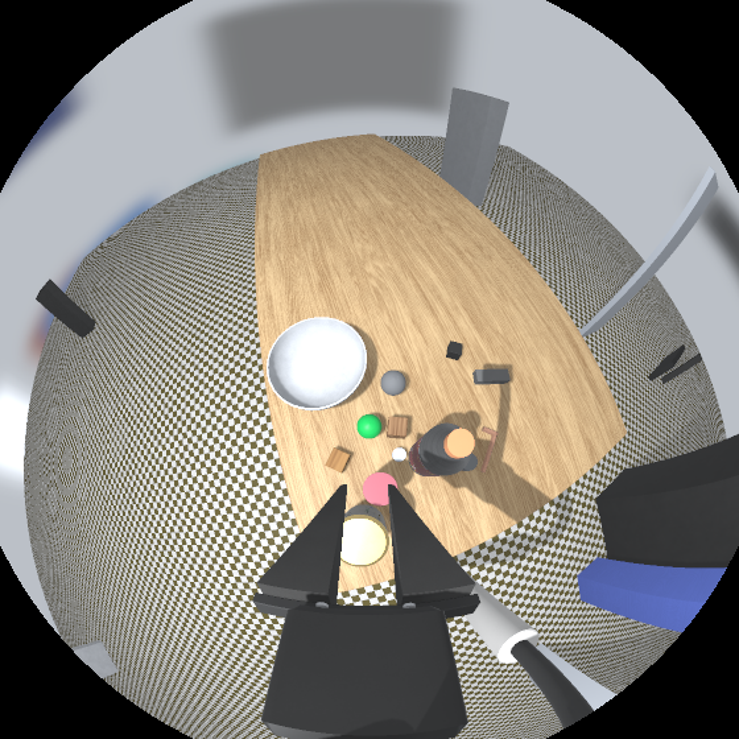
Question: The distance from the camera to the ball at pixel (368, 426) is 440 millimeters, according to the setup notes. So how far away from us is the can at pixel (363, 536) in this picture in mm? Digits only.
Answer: 281

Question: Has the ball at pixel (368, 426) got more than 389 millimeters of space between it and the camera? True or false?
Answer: true

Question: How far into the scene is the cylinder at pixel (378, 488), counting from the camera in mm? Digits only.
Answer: 350

